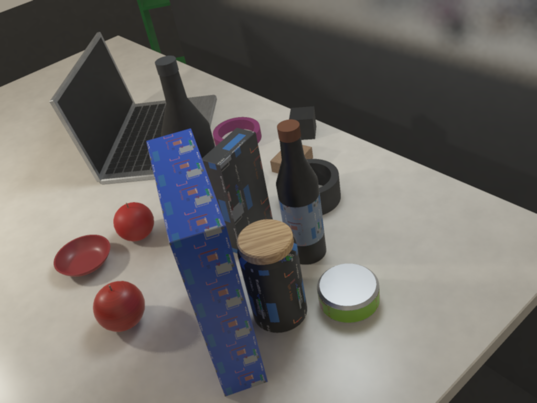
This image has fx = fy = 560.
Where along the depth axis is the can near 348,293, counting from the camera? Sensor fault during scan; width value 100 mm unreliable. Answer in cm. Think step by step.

True size ≈ 8.2 cm
Opposite edges: (318, 294), (379, 291)
Size in pixels = √((379 - 318)² + (294 - 291)²) = 61 px
Depth = focal length × true size / size in pixels = 560 × 8.2 / 61 = 75.3 cm
